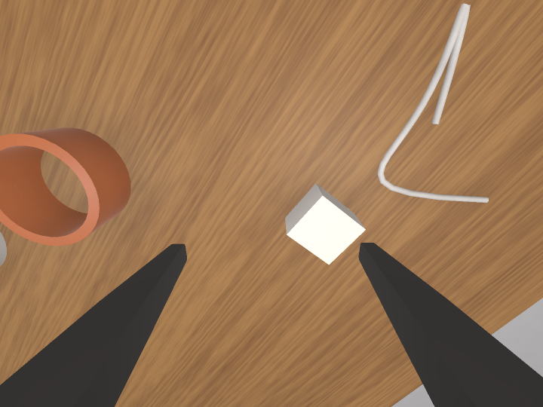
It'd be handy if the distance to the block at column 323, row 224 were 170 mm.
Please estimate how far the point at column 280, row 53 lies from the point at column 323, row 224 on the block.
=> Around 145 mm
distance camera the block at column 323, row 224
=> Around 220 mm
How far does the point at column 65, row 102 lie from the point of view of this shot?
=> Around 219 mm
